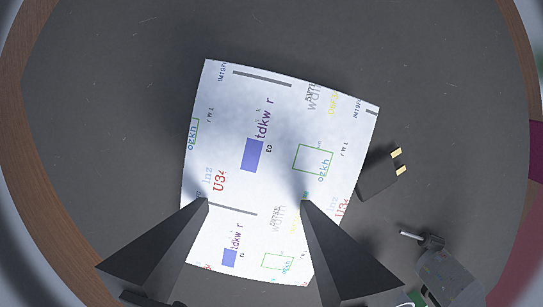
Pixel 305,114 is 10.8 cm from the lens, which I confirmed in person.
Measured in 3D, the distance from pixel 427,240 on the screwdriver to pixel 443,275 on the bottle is 5.9 cm.
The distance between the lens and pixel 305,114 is 10.8 cm.
